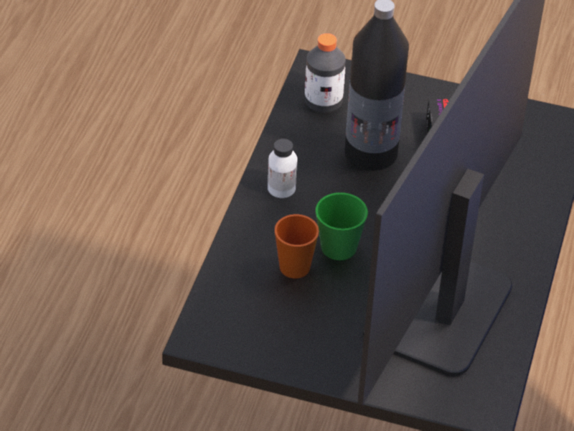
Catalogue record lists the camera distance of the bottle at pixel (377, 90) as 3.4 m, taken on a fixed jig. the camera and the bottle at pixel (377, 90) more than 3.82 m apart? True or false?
false
